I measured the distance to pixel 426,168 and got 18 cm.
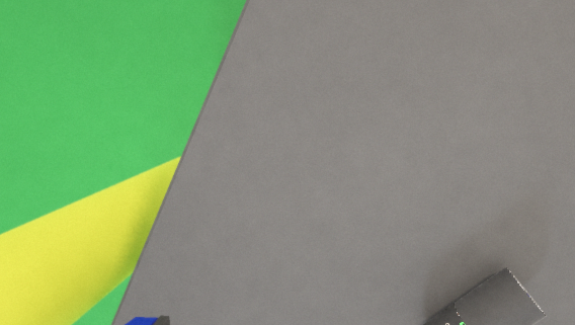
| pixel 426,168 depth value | 18 cm |
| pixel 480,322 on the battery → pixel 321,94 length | 12 cm |
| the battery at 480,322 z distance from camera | 17 cm |
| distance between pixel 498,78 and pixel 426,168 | 5 cm |
